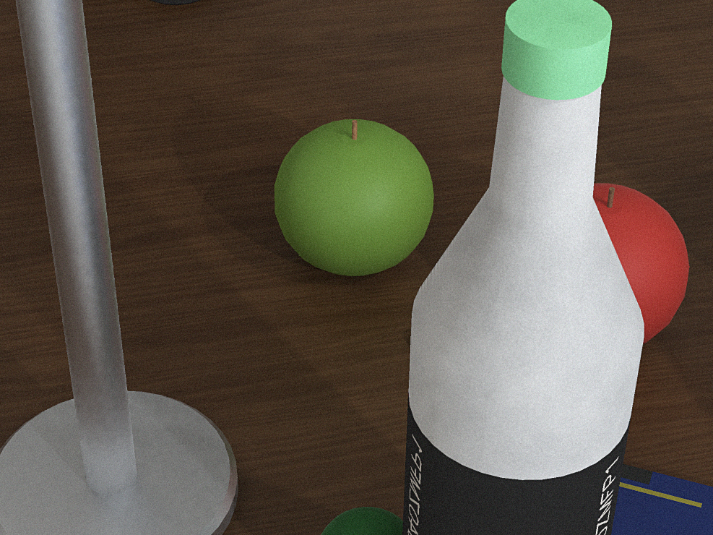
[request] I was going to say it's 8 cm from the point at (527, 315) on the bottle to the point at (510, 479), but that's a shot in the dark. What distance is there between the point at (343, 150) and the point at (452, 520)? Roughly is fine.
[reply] 28 cm
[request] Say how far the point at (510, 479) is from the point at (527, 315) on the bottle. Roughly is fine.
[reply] 6 cm
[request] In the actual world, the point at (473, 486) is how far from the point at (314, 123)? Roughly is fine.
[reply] 43 cm
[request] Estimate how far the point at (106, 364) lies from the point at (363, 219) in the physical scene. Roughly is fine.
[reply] 18 cm
